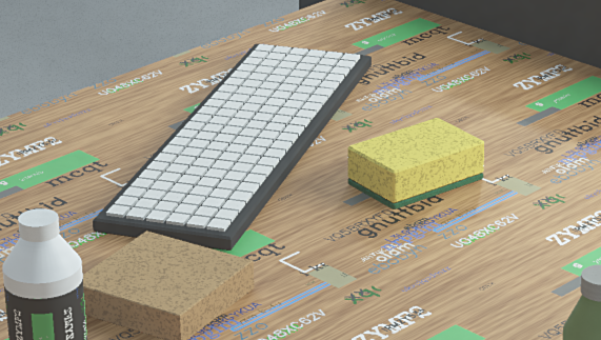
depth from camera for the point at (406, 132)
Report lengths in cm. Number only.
185
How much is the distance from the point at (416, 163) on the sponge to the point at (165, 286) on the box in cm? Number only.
29
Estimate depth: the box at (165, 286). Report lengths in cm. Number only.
161
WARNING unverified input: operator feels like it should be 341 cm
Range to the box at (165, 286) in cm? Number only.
161
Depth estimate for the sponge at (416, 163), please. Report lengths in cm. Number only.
179
